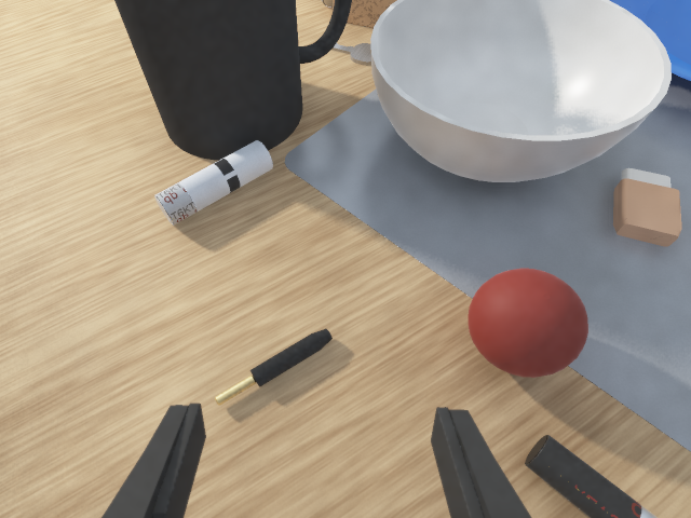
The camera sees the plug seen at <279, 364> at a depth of 18.4 centimetres.
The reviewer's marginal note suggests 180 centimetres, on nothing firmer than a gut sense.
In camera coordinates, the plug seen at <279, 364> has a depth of 18.4 centimetres.
